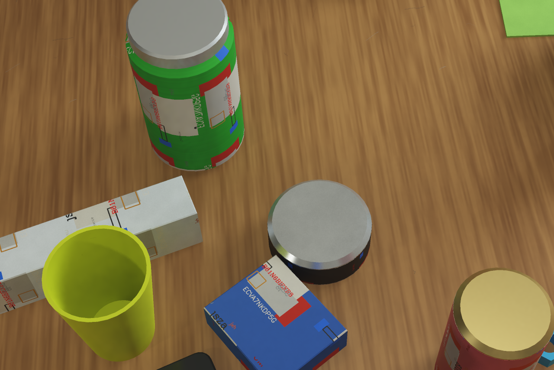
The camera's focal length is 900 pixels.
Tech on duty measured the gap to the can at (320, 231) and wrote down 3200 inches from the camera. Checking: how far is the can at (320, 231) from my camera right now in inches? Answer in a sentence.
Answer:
That 3200 inches doesn't fit this picture. I'd estimate 28.5 inches.
